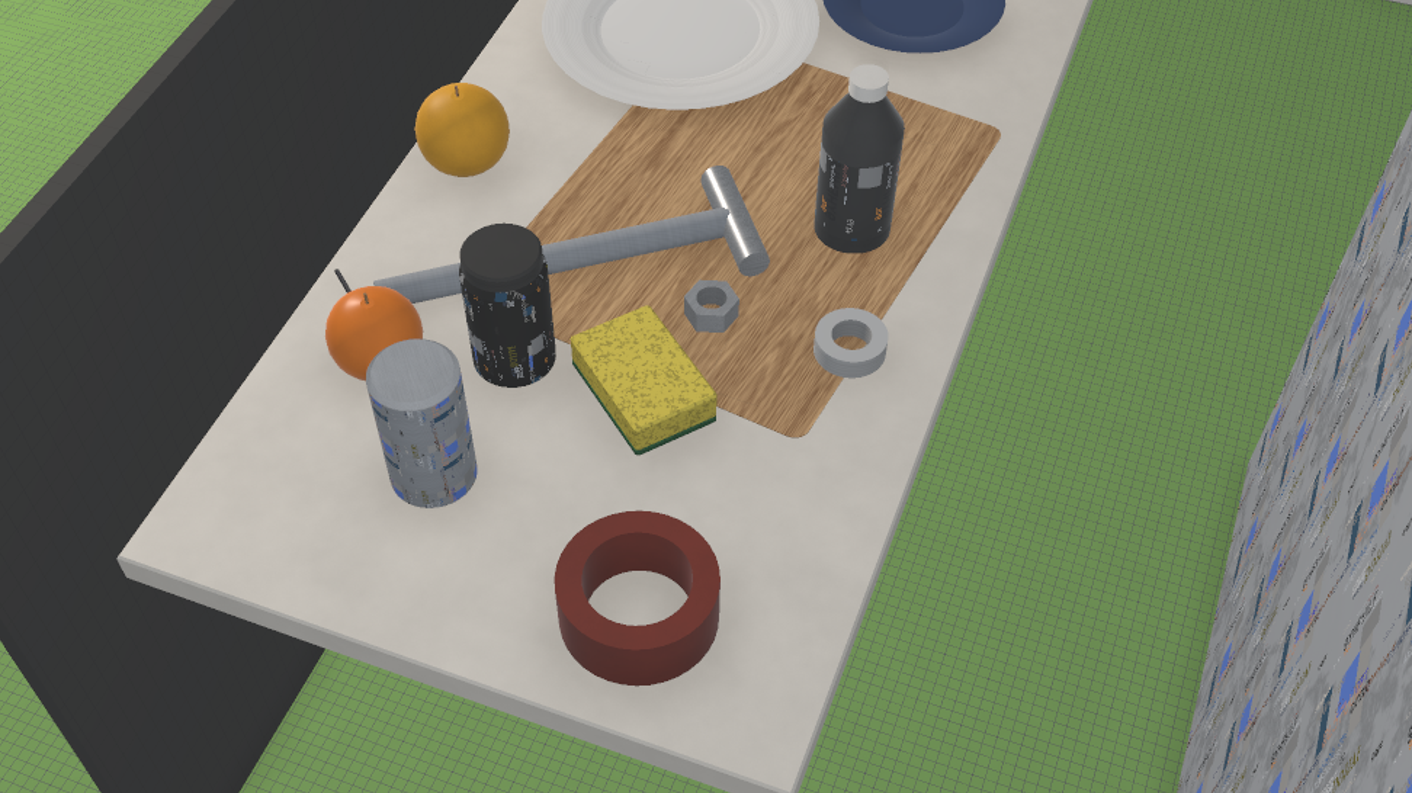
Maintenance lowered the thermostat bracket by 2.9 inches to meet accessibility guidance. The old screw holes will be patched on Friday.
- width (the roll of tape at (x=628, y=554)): 4.3 inches
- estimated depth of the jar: 45.9 inches
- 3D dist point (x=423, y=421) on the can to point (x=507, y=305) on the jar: 4.9 inches
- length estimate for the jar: 5.1 inches
